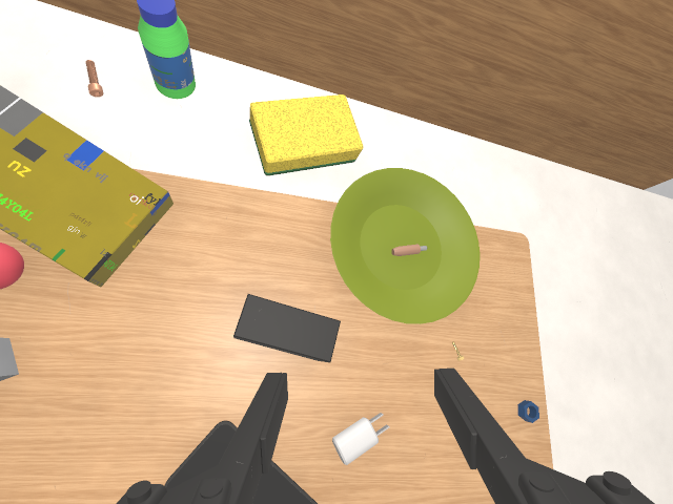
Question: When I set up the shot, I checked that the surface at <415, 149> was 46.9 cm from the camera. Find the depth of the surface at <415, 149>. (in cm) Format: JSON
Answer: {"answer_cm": 46.9}

